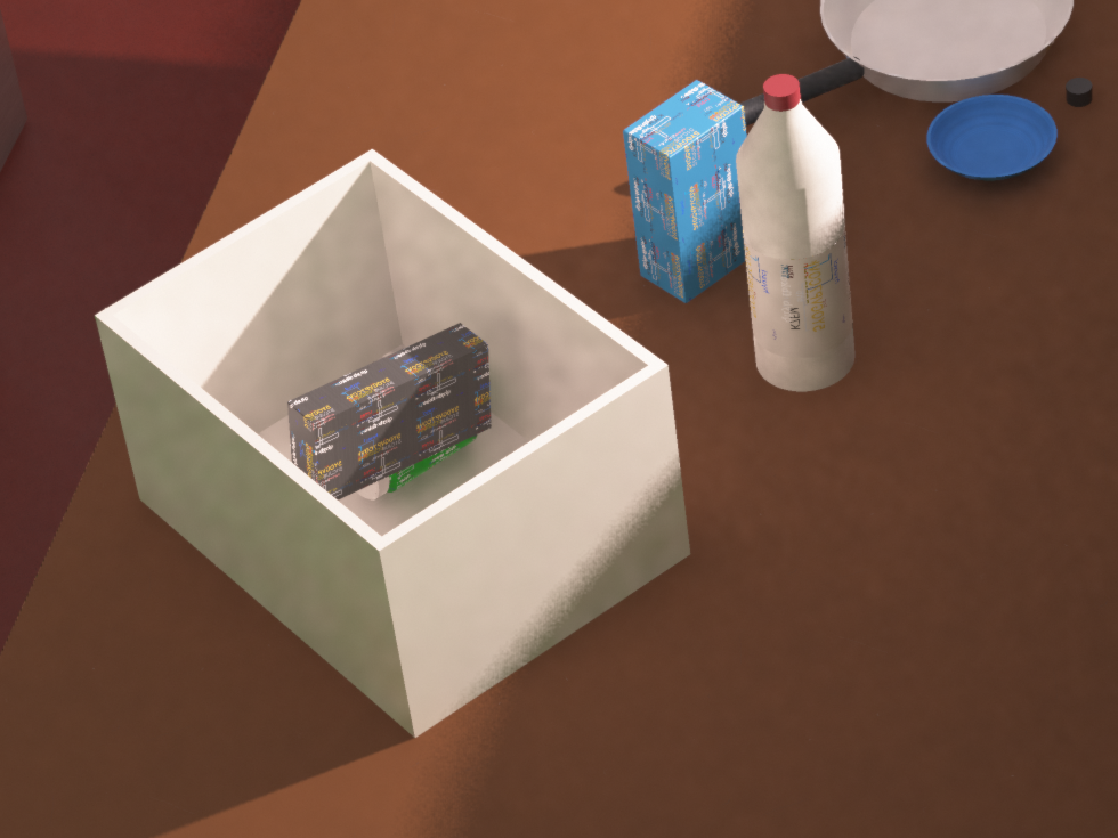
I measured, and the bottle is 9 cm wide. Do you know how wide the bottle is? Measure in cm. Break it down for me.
Physical size ~ 9.0 cm, as given
Answer: 9.0 cm
